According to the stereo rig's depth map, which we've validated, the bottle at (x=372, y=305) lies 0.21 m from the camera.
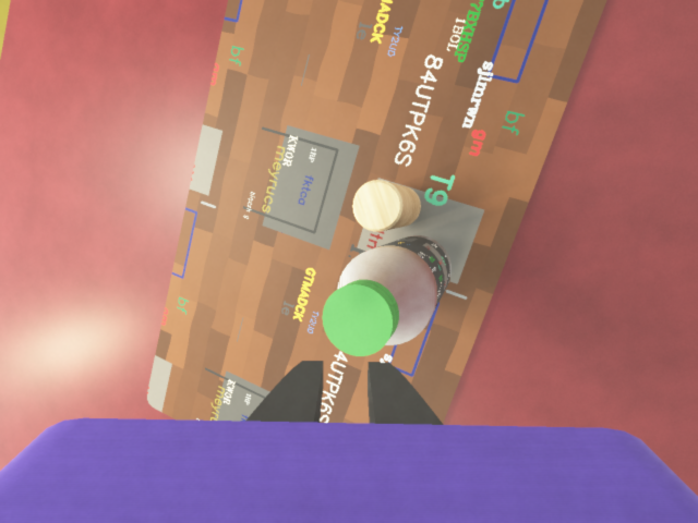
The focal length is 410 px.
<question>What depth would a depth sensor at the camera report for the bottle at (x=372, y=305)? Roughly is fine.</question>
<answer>0.21 m</answer>
